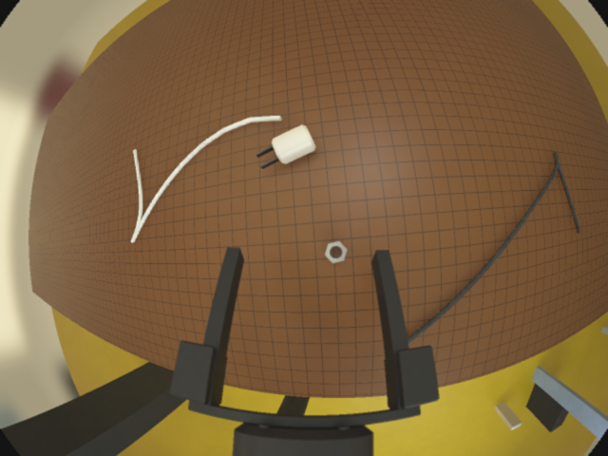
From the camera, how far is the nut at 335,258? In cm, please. Around 18 centimeters.
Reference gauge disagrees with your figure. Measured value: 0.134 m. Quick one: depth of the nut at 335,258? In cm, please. I'll go with the given 13.4 centimeters.
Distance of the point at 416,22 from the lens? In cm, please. The camera is 13.3 centimeters from the point at 416,22.
